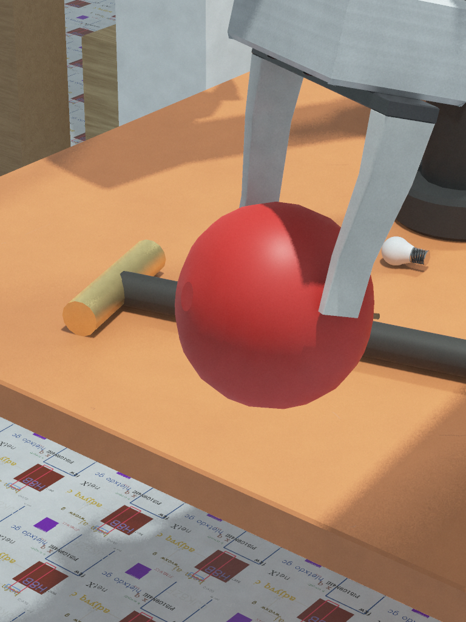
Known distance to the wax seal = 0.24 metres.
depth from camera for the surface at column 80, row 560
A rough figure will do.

approximately 2.23 metres

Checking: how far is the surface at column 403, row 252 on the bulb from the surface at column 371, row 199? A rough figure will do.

approximately 0.65 metres

